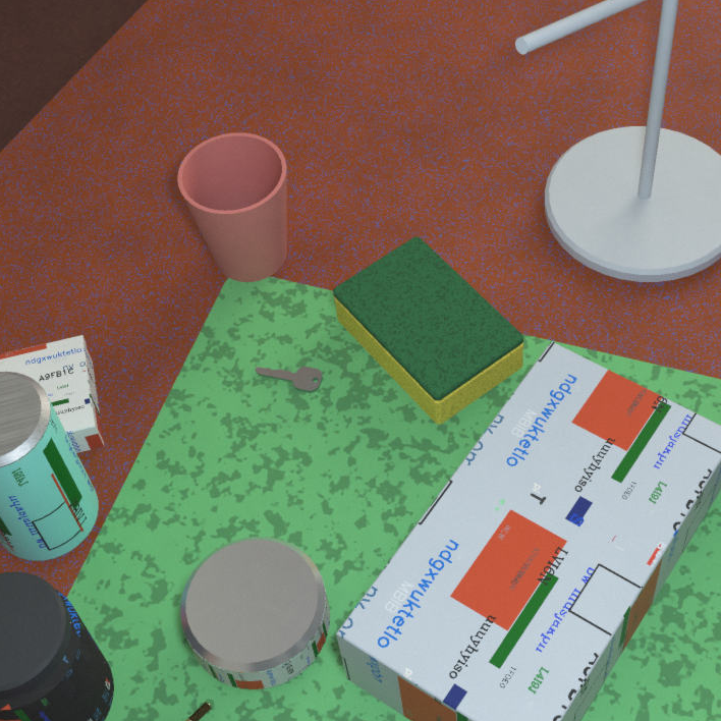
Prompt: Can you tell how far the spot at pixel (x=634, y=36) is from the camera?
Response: around 106.7 centimetres

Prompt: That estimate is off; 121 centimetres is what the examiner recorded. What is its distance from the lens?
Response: 121 centimetres

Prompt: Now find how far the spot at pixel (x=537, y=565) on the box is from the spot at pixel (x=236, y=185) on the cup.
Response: around 41.9 centimetres

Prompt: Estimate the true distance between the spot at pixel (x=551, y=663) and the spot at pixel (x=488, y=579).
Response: around 6.6 centimetres

